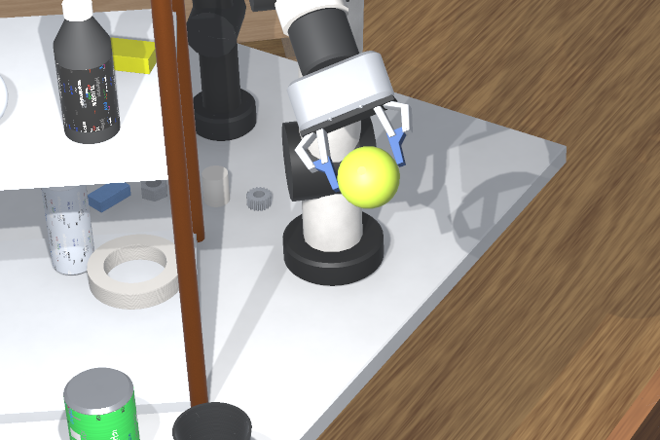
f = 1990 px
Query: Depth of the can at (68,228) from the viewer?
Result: 2.36 m.
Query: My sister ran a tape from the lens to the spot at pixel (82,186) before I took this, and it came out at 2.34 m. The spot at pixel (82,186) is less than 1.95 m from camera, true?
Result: No.
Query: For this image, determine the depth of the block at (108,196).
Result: 2.53 m.
